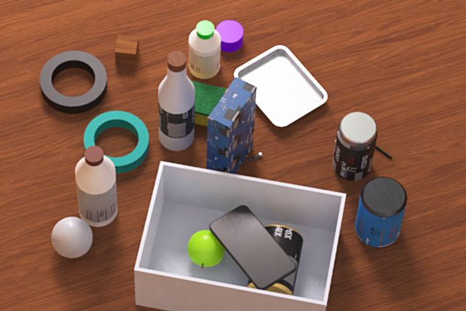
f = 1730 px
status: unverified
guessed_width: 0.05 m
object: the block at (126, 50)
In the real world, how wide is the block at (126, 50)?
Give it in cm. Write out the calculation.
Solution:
Depth ~ 299.0 cm
Opposite edges: (115, 49), (138, 51)
Apparent size = sqrt((138 - 115)**2 + (51 - 49)**2) = 23 px
Real size = depth * apparent size / focal length = 299.0 * 23 / 1730 = 4.0 cm
